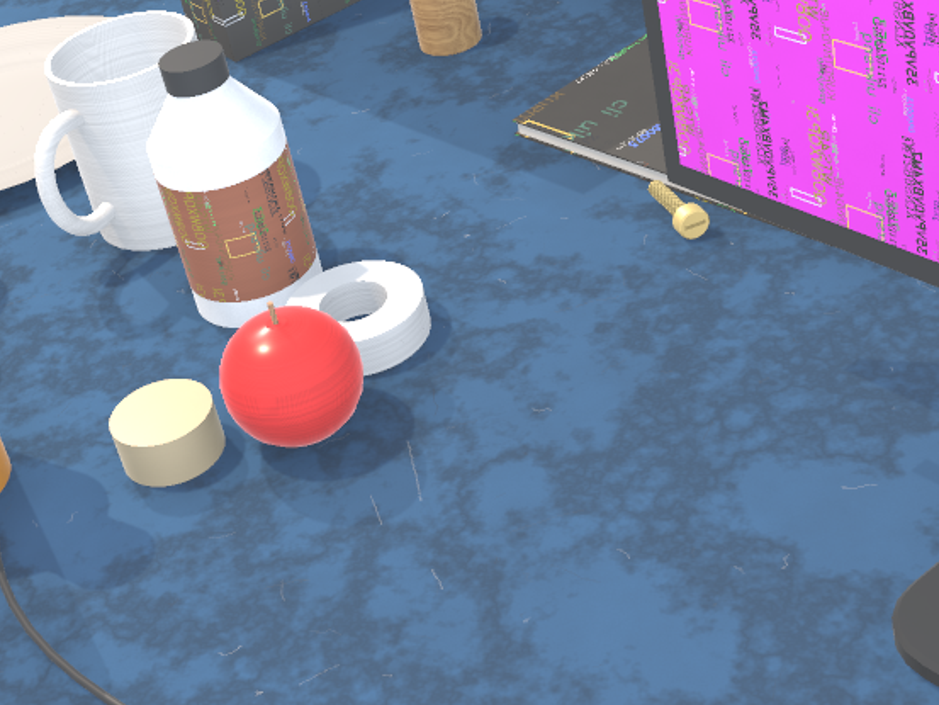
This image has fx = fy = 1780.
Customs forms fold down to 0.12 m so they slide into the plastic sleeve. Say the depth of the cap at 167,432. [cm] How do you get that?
Actual size ≈ 4.4 cm
Endpoints: (118, 449), (216, 416)
Size in pixels = √((216 - 118)² + (449 - 416)²) = 103 px
Distance from the camera = focal length × actual size / size in pixels = 1780 × 4.4 / 103 = 76.0 cm
